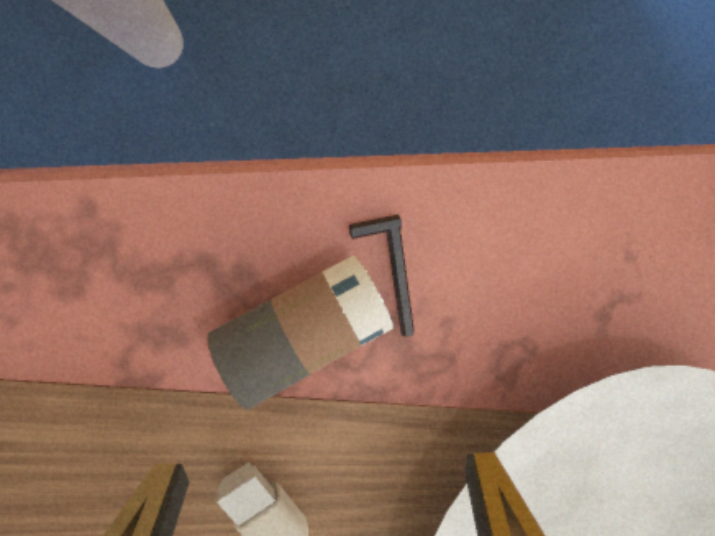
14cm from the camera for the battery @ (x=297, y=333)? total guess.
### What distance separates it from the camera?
The depth is 13.8cm.

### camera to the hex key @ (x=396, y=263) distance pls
It's about 16.1cm away.

